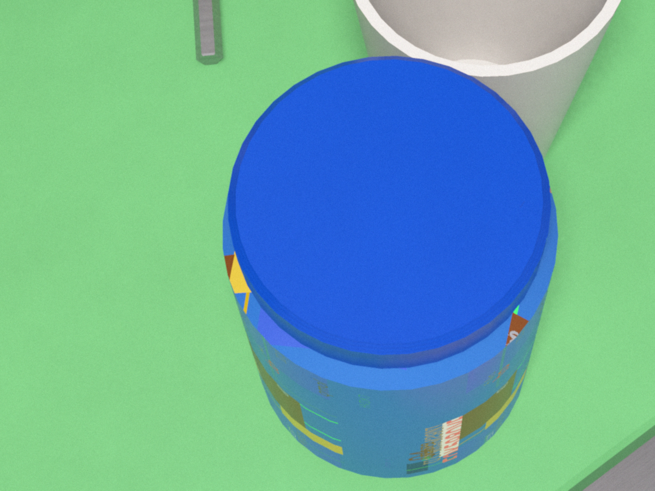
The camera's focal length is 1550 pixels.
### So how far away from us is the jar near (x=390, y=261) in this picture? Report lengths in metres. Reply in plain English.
The jar near (x=390, y=261) sits about 0.35 meters away.

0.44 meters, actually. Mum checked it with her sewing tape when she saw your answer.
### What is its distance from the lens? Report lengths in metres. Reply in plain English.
0.44 meters, going by the figure you gave.

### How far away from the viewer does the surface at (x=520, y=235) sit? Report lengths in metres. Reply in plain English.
0.441 meters from the camera.

